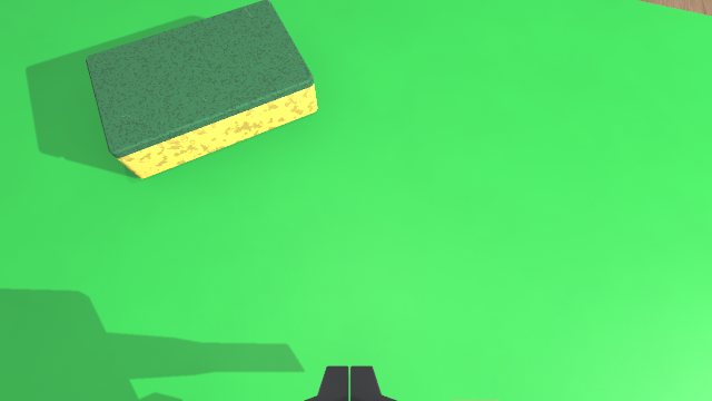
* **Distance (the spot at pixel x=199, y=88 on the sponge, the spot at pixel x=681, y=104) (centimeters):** 30
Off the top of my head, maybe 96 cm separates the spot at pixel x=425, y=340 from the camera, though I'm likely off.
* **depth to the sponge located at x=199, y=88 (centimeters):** 20.3
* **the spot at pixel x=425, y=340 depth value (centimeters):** 17.9
